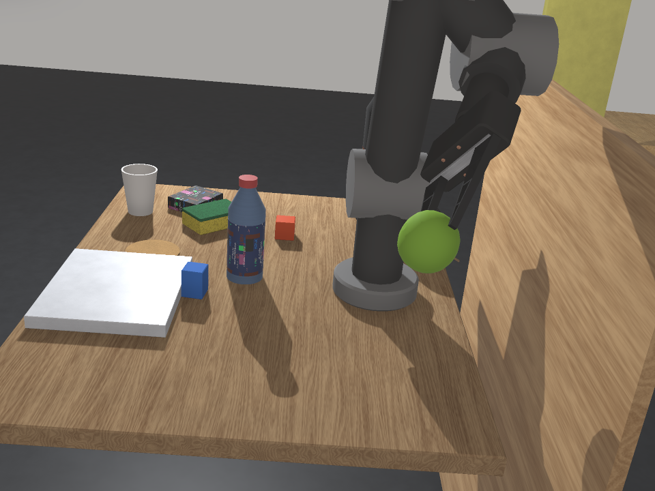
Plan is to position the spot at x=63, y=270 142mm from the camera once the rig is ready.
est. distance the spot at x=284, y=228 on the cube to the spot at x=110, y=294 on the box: 385mm
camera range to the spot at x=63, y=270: 1181mm
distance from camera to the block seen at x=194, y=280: 1159mm
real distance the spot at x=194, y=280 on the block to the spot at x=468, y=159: 488mm
